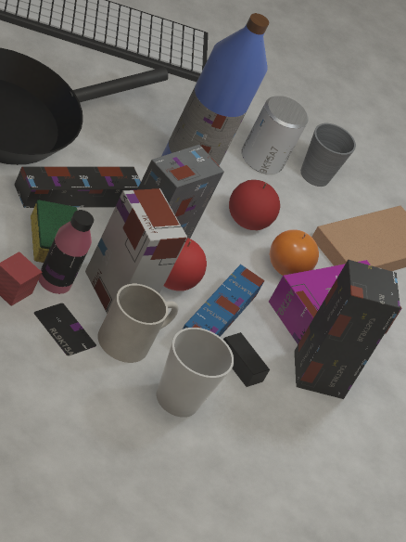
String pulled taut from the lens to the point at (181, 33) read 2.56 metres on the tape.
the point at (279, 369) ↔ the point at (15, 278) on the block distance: 0.31 metres
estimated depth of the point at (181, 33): 2.56 metres
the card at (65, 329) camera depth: 2.14 metres
